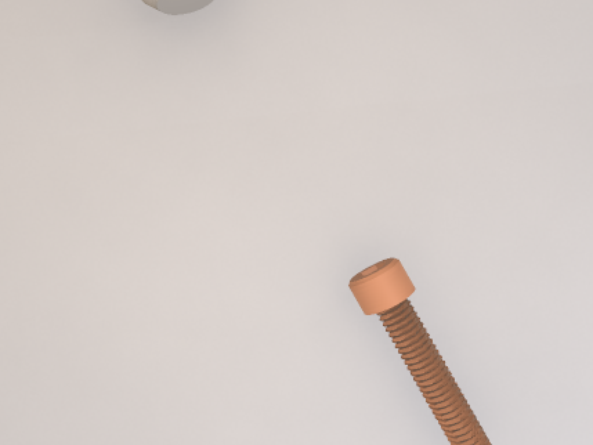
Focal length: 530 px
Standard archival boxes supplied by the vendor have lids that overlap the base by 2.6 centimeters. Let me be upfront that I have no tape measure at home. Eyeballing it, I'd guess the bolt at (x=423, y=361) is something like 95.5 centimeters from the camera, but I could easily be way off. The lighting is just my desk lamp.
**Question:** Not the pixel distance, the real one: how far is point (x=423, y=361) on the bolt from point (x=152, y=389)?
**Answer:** ~6.1 centimeters

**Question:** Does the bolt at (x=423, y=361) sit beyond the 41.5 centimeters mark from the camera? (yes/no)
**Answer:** No

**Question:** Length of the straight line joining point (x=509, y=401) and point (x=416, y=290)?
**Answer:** ~3.3 centimeters

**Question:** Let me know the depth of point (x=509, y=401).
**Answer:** ~12.8 centimeters

